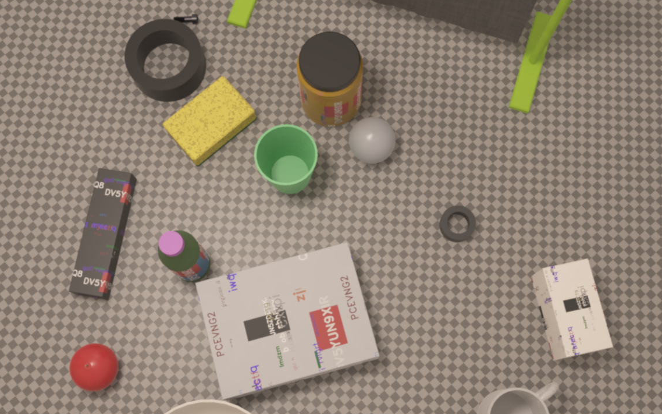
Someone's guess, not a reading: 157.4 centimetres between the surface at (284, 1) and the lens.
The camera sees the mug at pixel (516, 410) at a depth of 118 centimetres.
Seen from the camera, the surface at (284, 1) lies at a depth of 132.9 centimetres.
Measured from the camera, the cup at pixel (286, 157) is 126.7 centimetres away.
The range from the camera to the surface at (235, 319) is 115.6 centimetres.
